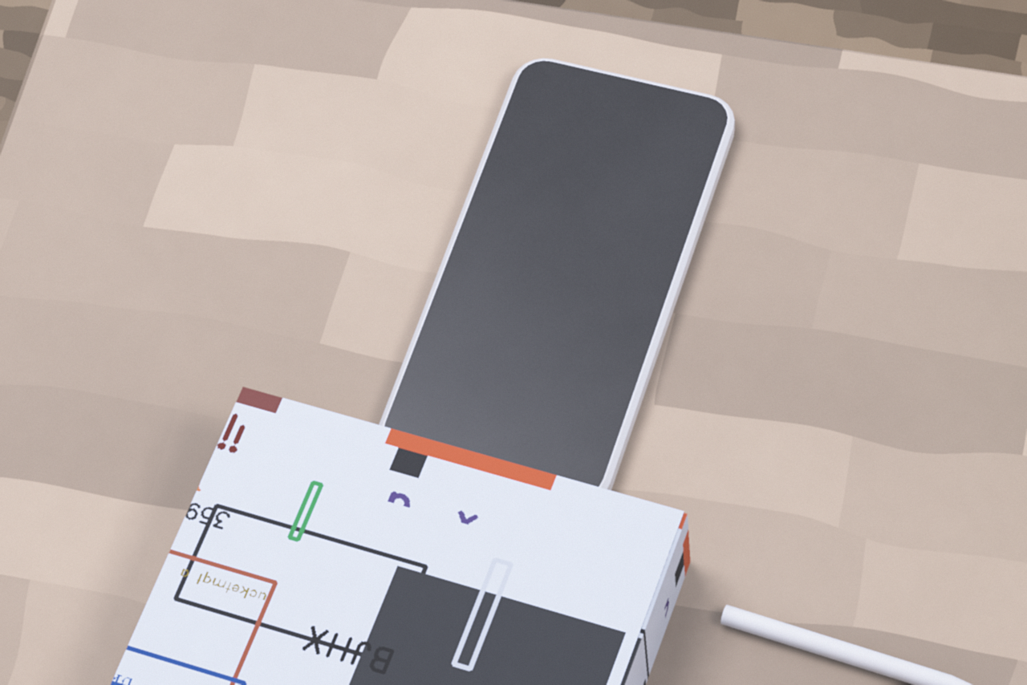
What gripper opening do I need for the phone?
72 mm
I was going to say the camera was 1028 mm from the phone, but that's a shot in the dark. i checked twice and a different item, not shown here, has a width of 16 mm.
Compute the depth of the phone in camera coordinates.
1033 mm
